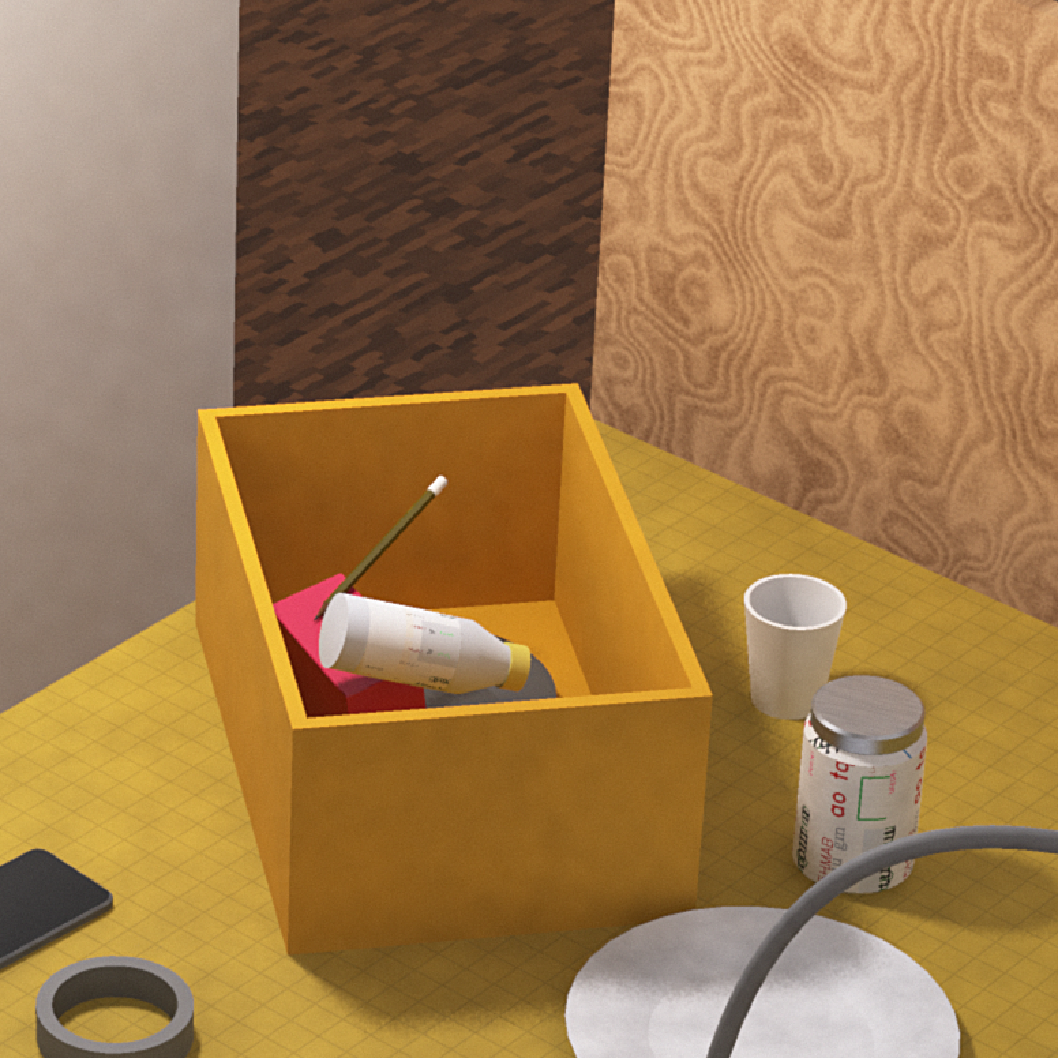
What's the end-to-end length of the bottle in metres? 0.14
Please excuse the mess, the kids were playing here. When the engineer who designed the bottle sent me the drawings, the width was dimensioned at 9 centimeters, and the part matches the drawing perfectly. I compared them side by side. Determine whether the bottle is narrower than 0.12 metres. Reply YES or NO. YES
